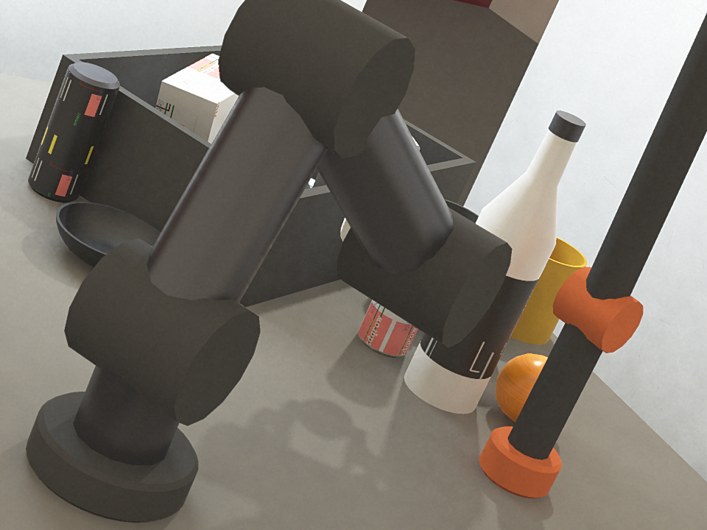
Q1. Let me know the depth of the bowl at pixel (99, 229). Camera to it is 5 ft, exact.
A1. 5 ft.

